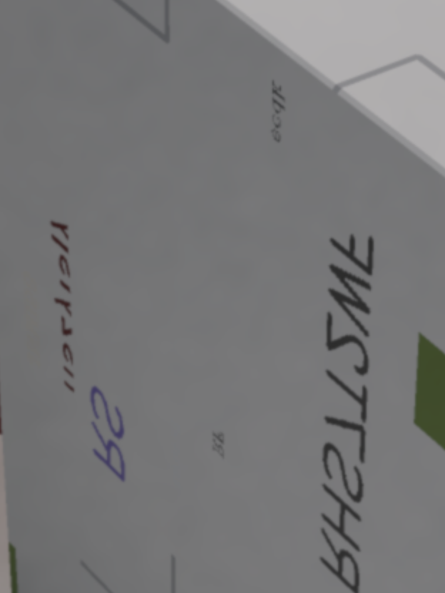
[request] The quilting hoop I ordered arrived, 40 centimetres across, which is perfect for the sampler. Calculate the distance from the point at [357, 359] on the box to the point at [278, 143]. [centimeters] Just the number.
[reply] 4
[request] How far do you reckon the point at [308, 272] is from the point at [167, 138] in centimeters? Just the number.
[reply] 4.5
